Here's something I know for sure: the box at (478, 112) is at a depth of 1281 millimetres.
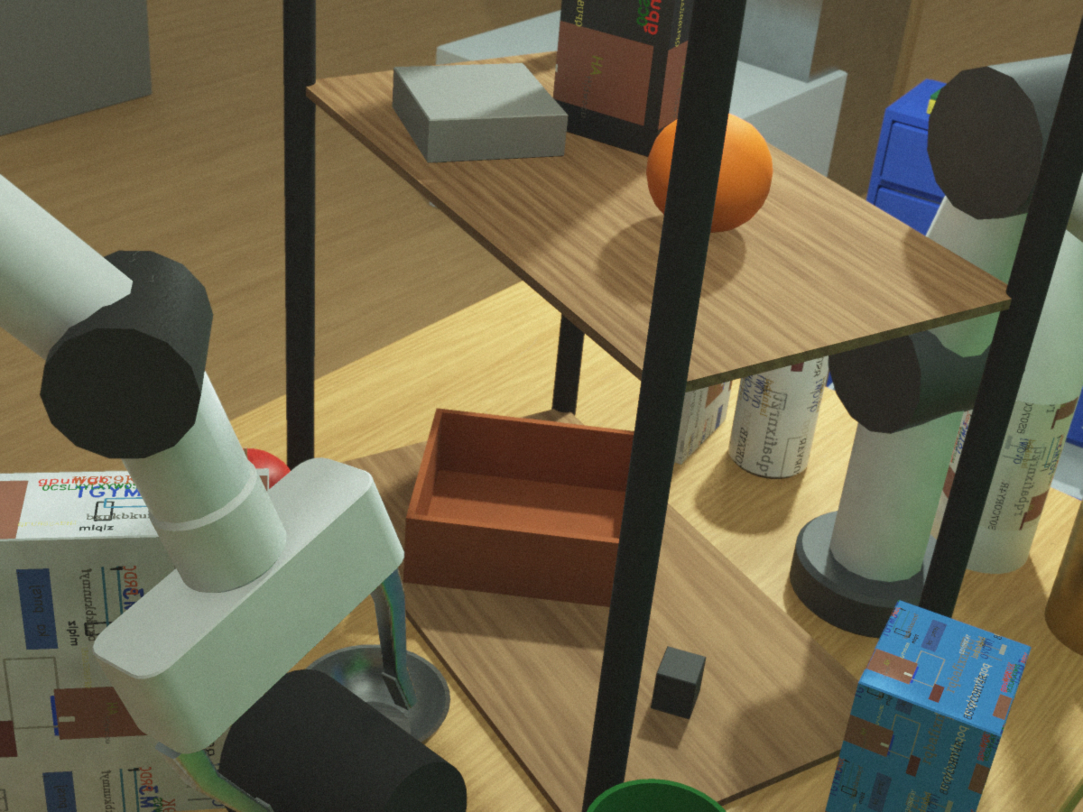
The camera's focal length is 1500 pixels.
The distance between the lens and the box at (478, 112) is 1281 millimetres.
